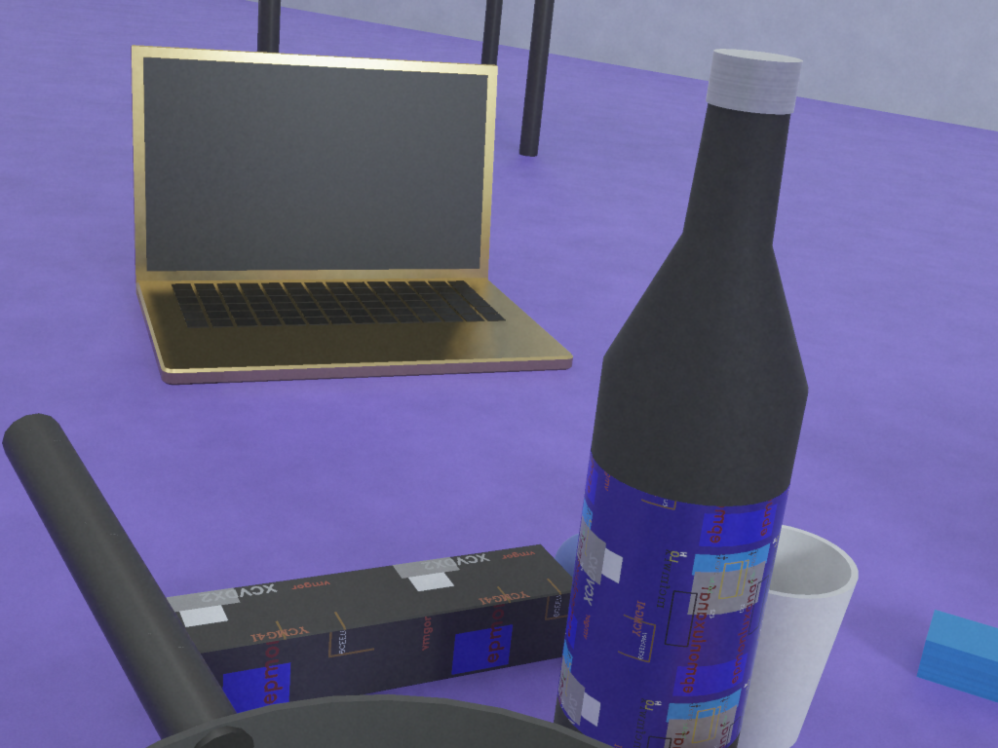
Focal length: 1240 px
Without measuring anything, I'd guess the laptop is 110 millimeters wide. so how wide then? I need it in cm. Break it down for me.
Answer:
Depth: about 109.5 cm
Edge pixels: (133, 215), (490, 202)
Span in the image = sqrt((490 - 133)^2 + (215 - 202)^2) = 357 px
Physical span = depth * span in the image / focal length = 109.5 * 357 / 1240 = 31.5 cm
